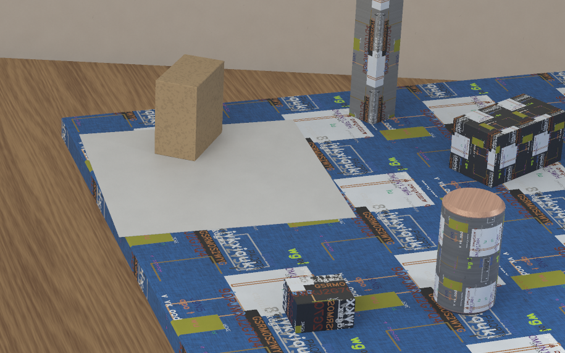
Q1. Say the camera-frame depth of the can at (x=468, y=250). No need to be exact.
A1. 1.9 metres

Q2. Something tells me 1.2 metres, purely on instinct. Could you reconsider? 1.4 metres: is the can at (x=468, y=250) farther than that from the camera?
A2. yes

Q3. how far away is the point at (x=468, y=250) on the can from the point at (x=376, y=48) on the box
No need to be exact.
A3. 0.5 metres

